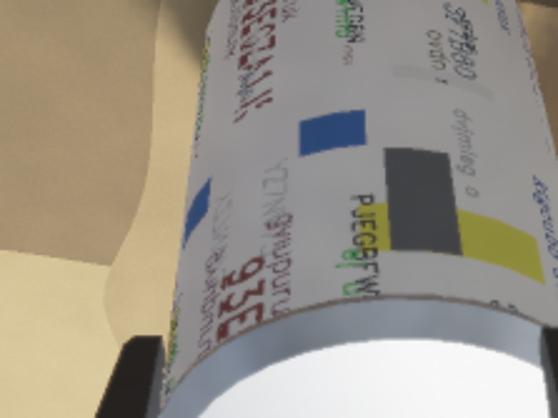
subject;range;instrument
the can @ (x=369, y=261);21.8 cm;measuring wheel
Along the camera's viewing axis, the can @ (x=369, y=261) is 21.8 cm out.
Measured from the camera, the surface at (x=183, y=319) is 24.3 cm away.
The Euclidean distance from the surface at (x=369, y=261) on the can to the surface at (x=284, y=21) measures 9.2 cm.
